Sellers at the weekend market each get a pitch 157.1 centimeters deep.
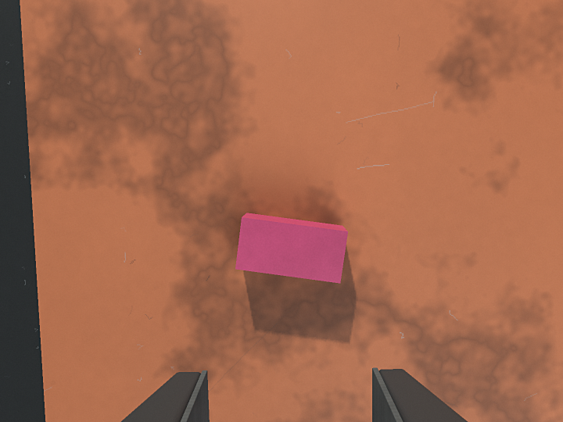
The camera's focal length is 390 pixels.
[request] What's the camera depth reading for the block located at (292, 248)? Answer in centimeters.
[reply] It's 19.8 centimeters away.
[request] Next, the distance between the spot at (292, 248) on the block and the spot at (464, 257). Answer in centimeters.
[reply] It's about 10.1 centimeters.
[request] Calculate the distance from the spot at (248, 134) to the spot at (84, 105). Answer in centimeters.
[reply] Around 9.3 centimeters, point to point.
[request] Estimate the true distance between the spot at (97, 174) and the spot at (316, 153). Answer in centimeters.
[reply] approx 12.4 centimeters
